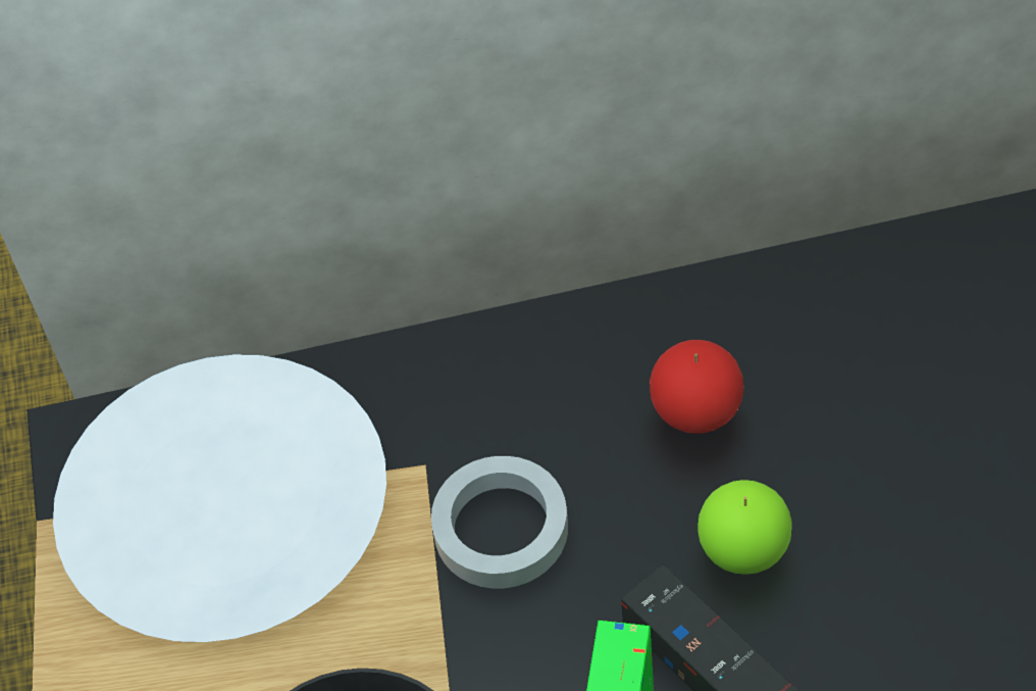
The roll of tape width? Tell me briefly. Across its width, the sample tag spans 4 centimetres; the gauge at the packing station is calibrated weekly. 11 centimetres
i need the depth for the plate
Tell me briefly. Around 167 centimetres.
